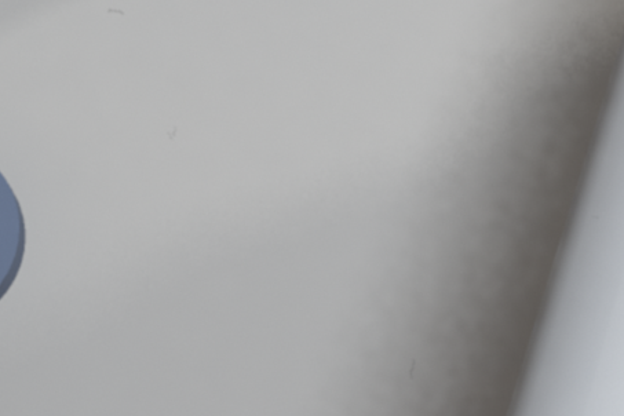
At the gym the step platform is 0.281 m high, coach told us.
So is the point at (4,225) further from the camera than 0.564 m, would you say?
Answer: yes
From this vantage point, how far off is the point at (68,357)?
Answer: roughly 0.711 m
